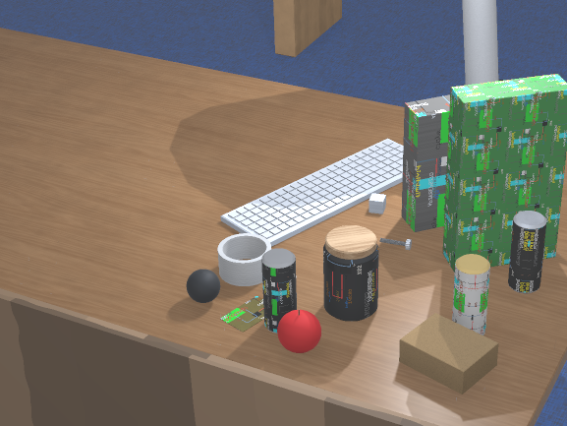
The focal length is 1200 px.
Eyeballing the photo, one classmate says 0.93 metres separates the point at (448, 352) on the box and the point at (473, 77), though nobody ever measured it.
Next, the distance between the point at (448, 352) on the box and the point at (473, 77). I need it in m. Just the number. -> 0.72
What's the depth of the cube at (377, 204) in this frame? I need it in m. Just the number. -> 2.22
